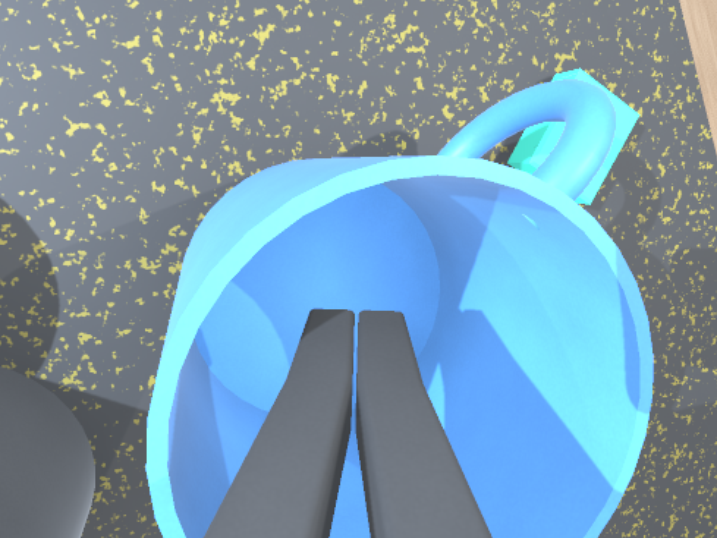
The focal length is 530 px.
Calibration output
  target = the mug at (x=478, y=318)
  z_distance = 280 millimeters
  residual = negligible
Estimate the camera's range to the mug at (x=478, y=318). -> 280 millimeters.
